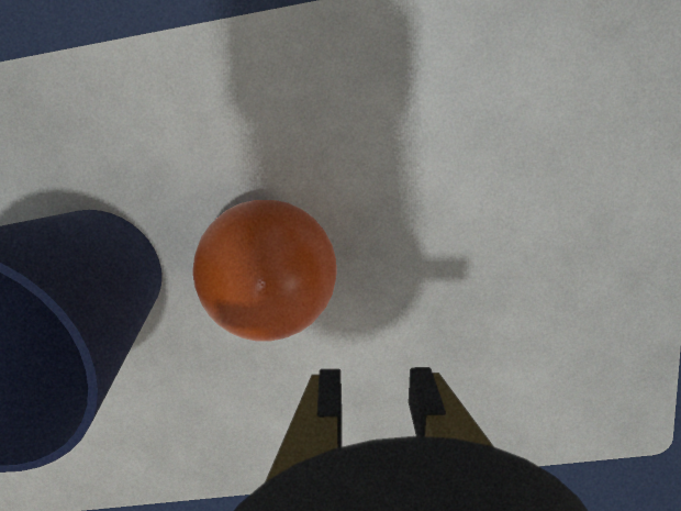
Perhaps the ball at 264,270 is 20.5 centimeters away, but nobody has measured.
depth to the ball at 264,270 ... 16.6 centimeters
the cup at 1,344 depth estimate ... 20 centimeters
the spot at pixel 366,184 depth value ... 20.9 centimeters
